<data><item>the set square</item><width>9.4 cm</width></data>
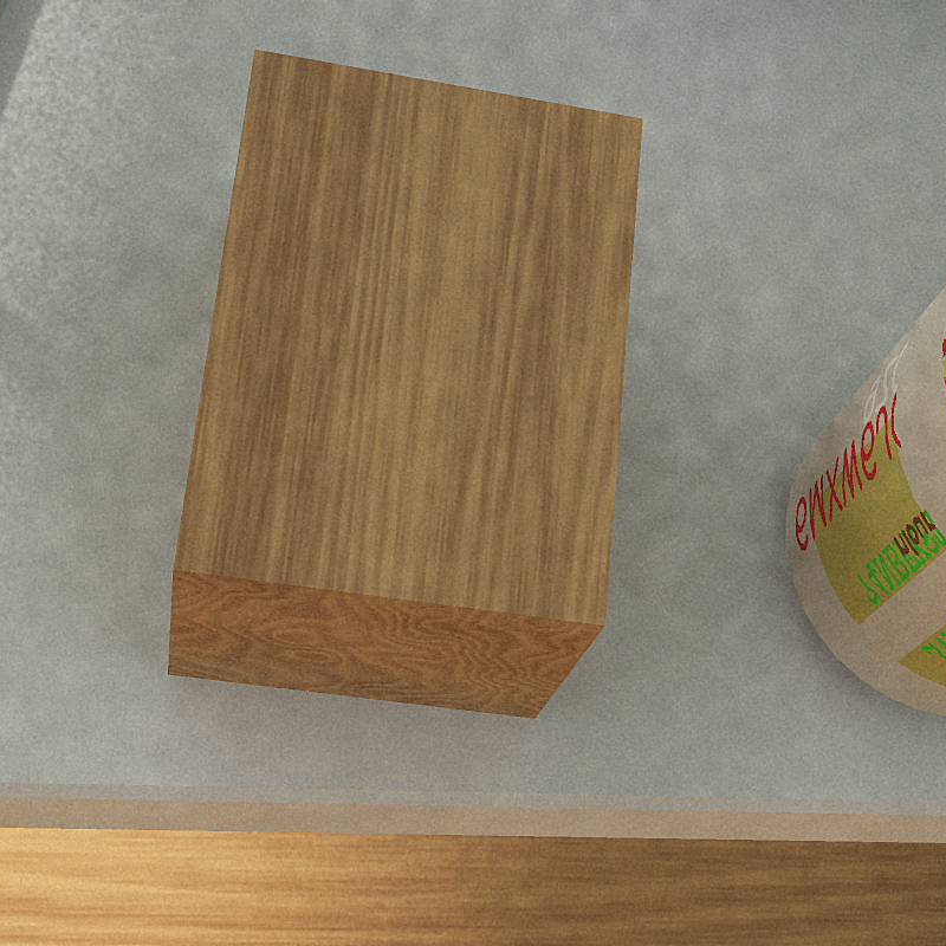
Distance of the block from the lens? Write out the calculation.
Actual span: about 6.1 cm
Edge pixels: (206, 361), (619, 411)
Span in pixels = sqrt((619 - 206)^2 + (411 - 361)^2) = 416 px
Focal length: about 2040 px
Distance = focal length * actual span / span in pixels = 2040 * 6.1 / 416 = 29.9 cm
